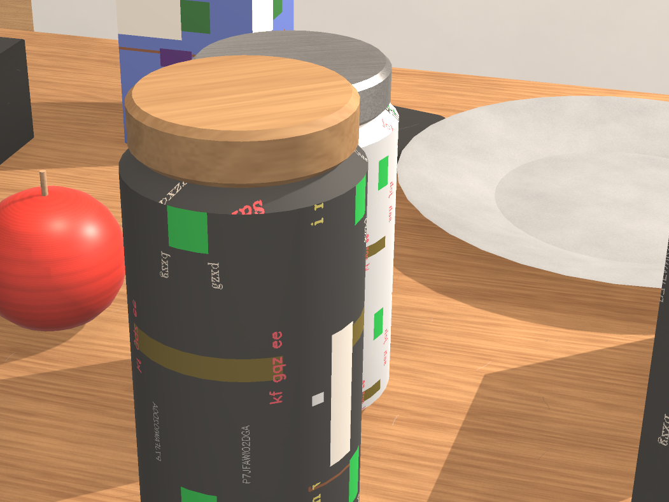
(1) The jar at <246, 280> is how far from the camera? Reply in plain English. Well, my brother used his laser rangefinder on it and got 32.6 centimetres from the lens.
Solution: 32.6 centimetres from the camera.
